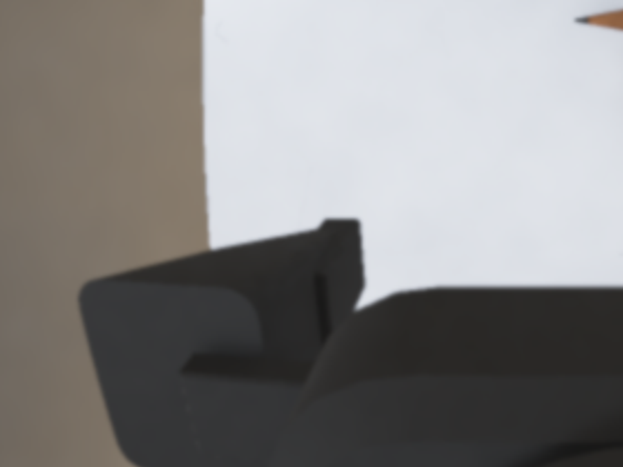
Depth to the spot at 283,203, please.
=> About 11.3in.
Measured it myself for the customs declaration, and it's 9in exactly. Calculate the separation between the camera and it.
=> The depth is 9in.
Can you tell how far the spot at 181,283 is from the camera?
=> That's 3in.
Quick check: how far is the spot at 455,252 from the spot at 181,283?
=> It comes to 6in.
